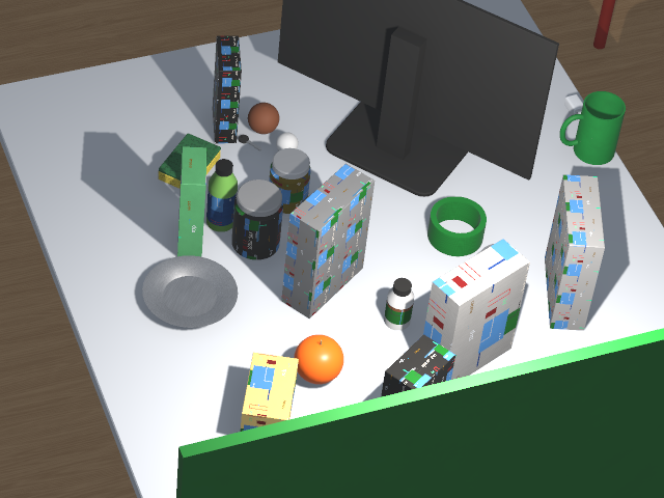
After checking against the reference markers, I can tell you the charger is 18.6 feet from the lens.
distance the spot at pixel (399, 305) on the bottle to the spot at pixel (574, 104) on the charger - 2.9 feet
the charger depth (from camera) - 18.6 feet
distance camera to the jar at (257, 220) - 17.1 feet
